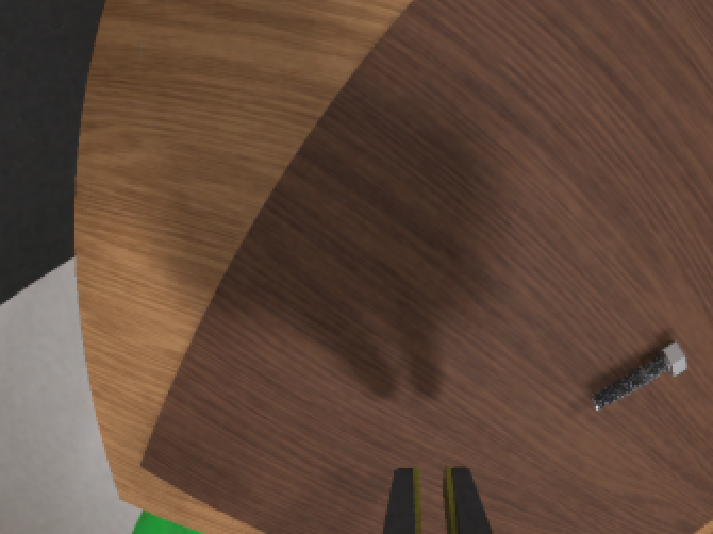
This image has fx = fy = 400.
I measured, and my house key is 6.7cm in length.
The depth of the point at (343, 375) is 14.2cm.
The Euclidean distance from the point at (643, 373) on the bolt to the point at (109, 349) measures 22.6cm.
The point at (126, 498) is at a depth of 20.4cm.
